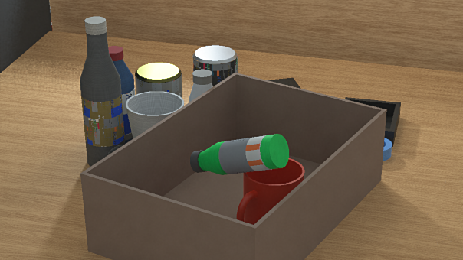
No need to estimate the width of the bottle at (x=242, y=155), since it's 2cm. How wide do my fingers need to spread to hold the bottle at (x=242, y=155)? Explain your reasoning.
Actual size ≈ 2.0 cm (your figure)
So the width is 2.0 cm.
